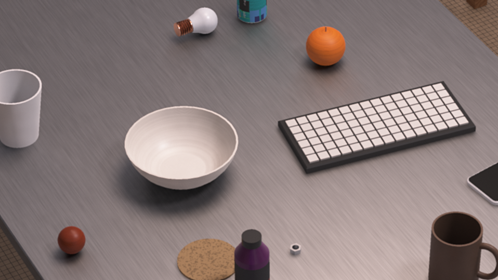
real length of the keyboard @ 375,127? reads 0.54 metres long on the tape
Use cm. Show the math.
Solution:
True size = 54.0 cm (from the question)
So the length is 54.0 cm.
